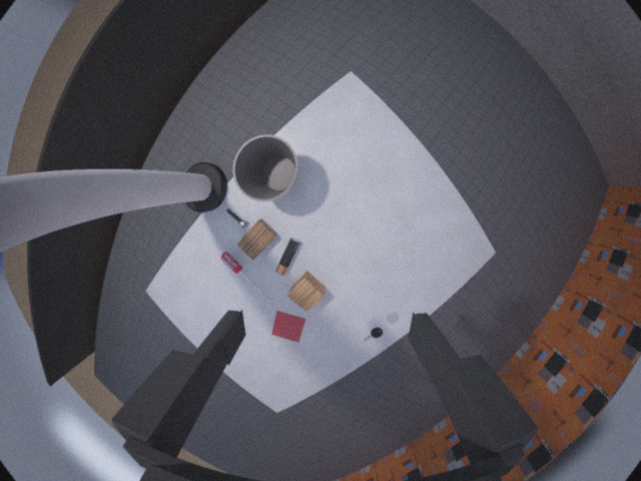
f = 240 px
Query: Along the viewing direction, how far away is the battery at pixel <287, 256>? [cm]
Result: 39.6
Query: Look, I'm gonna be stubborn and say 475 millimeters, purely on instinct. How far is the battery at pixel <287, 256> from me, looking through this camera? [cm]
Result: 39.6
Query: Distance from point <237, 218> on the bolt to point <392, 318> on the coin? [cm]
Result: 33.3
